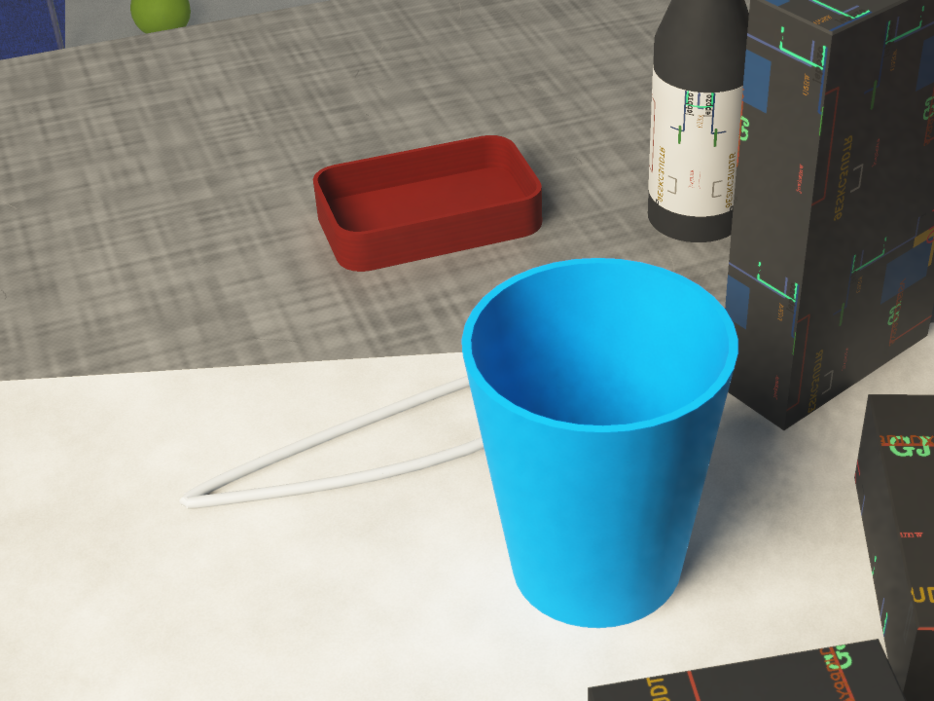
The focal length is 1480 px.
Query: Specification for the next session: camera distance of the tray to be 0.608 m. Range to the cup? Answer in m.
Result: 0.46 m
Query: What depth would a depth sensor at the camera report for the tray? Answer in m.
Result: 0.72 m
